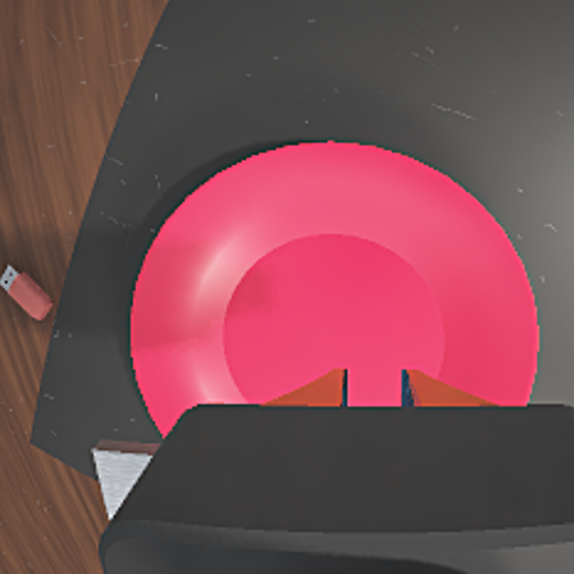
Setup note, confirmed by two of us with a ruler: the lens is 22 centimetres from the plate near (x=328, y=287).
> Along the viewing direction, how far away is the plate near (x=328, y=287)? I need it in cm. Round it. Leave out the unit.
22
